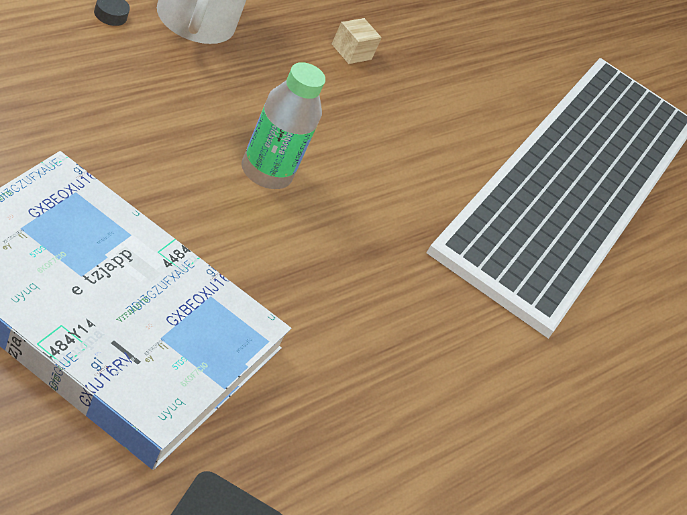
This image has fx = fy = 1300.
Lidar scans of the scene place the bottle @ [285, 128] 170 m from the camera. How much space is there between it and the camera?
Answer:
Roughly 1.083 m. The 170 m figure must have the wrong number or unit.
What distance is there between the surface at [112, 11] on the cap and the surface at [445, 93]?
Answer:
about 0.346 m
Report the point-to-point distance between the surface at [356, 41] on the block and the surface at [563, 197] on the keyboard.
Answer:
about 0.255 m
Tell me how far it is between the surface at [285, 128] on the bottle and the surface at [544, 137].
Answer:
about 0.331 m
